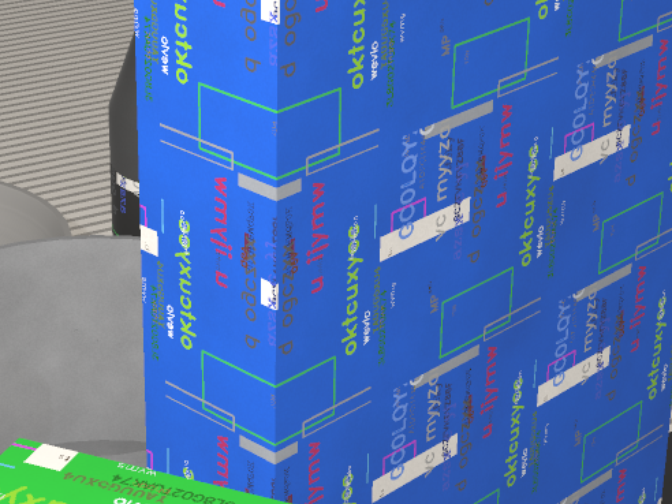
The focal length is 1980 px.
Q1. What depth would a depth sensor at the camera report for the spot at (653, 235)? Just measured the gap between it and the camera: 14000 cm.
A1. It looks closer to 67 cm, so I'd double-check that 14000 cm.

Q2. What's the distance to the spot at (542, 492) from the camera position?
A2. 66.8 cm

